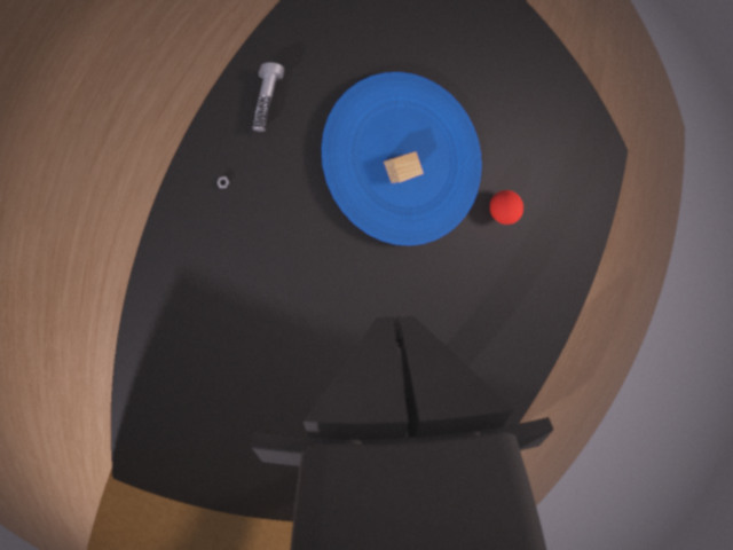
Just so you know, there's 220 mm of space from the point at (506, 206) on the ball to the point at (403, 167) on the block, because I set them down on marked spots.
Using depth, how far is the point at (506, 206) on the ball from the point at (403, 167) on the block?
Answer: 220 mm
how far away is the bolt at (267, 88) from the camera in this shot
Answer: 349 mm
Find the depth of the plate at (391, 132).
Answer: 450 mm
